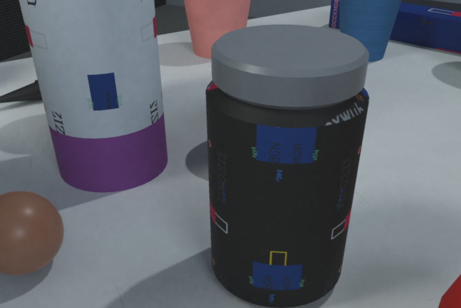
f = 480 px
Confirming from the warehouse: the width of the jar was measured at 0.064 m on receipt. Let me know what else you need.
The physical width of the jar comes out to 0.064 m.
